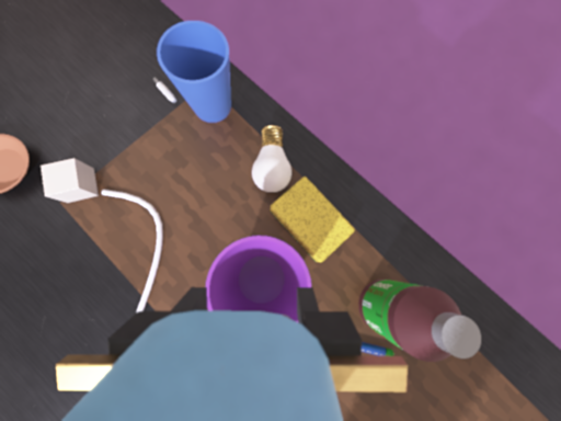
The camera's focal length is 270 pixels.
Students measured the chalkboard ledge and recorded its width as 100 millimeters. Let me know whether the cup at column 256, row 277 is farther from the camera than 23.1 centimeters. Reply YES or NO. YES
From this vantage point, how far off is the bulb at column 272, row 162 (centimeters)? 31.6 centimeters
